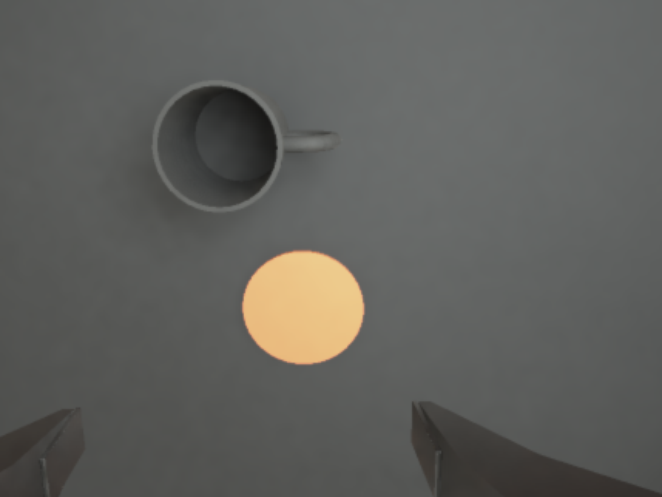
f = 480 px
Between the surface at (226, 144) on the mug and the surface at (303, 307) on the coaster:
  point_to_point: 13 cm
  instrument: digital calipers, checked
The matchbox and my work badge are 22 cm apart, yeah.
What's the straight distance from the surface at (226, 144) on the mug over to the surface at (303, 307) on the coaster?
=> 13 cm
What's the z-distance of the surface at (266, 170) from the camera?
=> 32.4 cm
